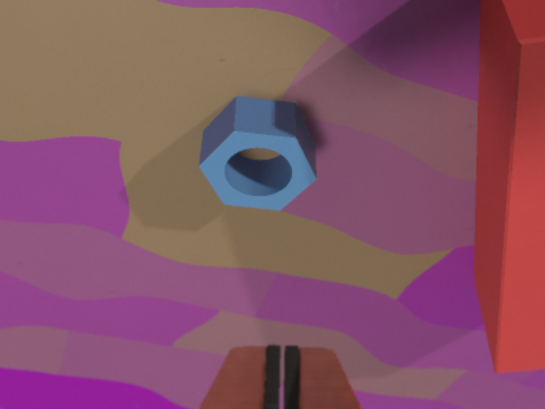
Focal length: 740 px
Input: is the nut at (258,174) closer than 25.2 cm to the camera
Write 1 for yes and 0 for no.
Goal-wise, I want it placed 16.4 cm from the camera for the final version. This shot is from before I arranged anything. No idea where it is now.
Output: 1
